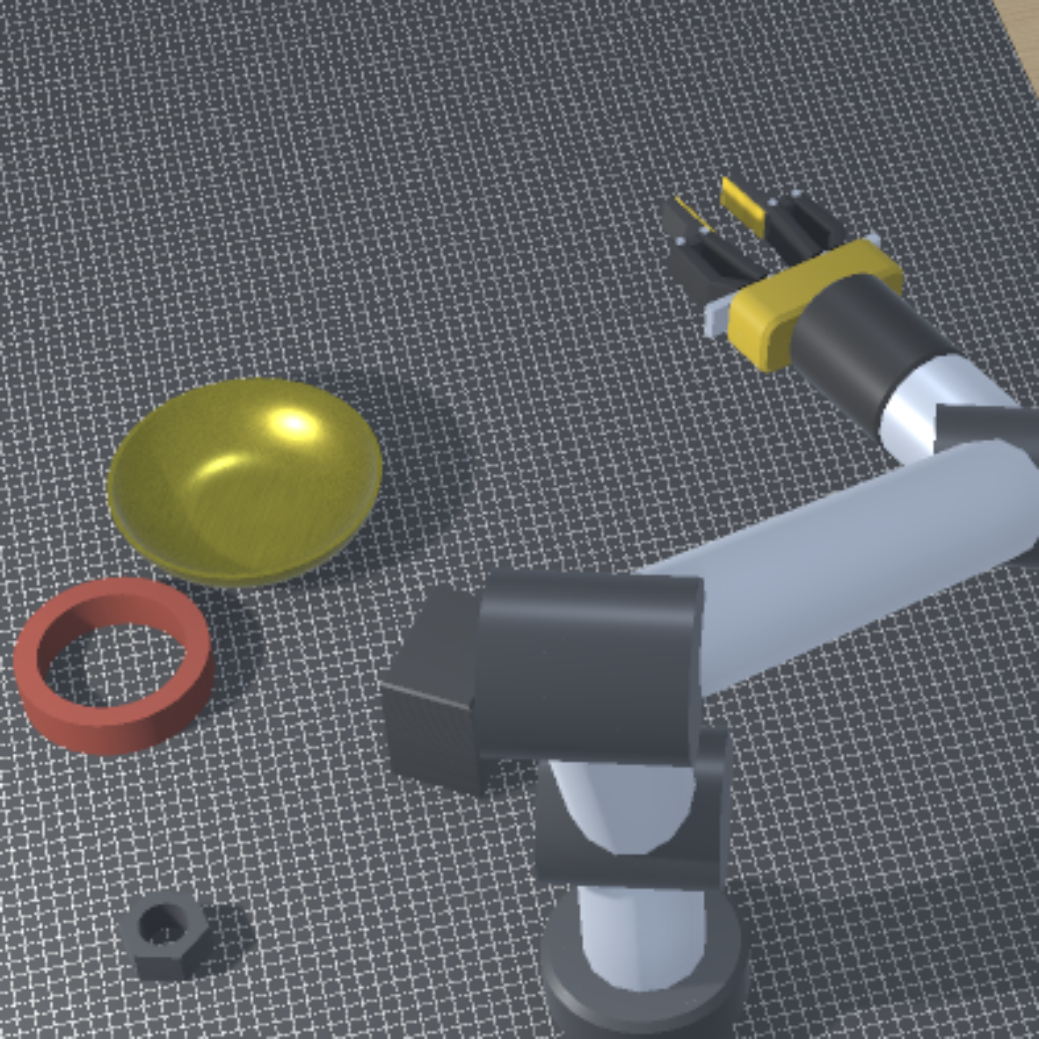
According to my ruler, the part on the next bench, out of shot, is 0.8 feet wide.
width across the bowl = 0.5 feet
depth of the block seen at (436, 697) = 5.7 feet
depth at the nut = 5.6 feet
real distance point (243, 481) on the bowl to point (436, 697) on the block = 0.8 feet
